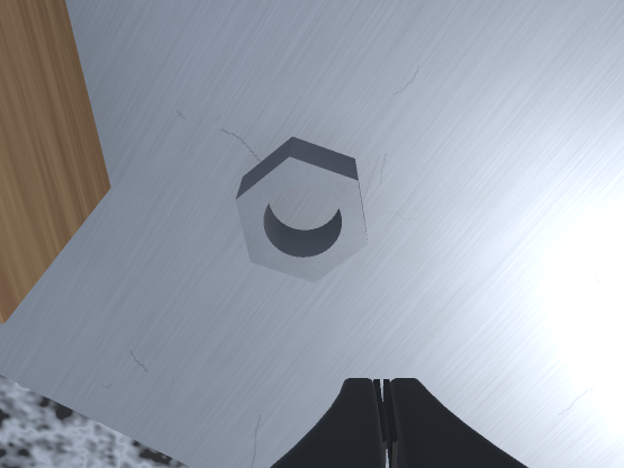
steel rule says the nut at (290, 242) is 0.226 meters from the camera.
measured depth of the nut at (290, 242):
0.226 meters.
